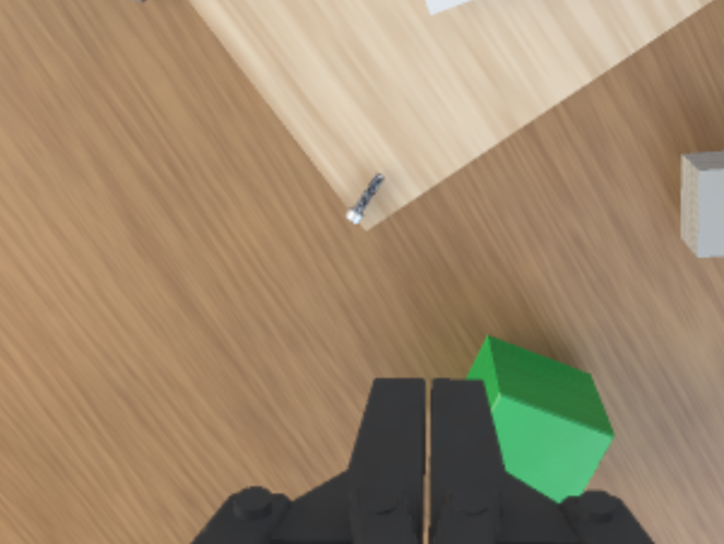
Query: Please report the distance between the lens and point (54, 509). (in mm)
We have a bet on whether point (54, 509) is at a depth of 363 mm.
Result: about 403 mm
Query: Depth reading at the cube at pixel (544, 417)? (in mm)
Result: about 329 mm
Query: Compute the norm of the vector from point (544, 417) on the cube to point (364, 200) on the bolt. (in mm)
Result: about 100 mm
